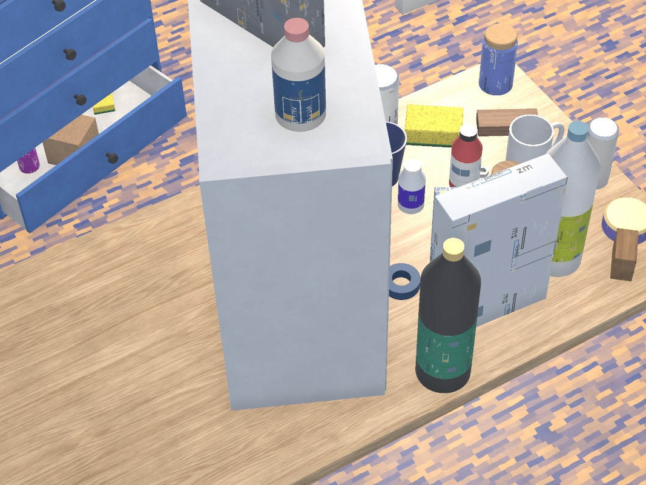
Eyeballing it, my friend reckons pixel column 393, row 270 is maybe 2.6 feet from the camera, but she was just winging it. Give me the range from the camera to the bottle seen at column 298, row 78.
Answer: ~5.4 feet
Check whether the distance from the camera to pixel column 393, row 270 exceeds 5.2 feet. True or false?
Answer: True
